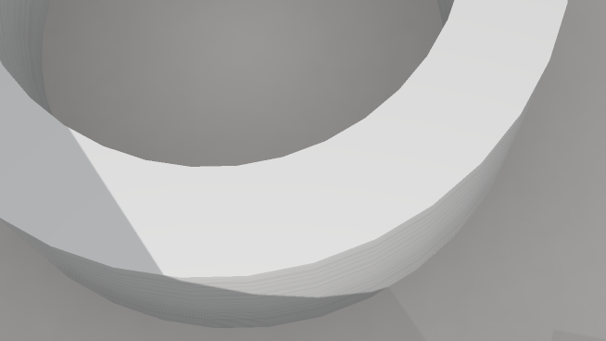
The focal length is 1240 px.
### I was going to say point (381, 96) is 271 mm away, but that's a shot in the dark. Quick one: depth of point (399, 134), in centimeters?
17.8 cm

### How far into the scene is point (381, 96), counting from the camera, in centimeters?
23 cm

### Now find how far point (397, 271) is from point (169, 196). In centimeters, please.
5.1 cm

